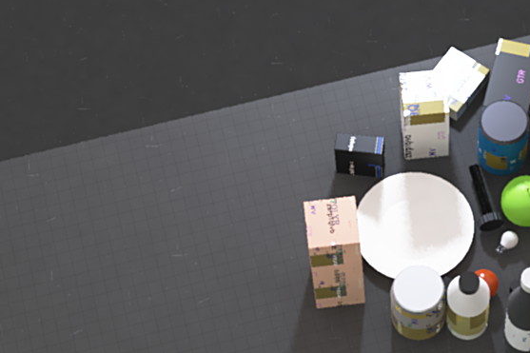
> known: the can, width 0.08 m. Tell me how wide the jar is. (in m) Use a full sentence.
The jar measures 0.08 m across.
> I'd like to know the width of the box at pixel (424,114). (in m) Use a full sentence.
The box at pixel (424,114) has a width of 0.08 m.
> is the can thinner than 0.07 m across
No
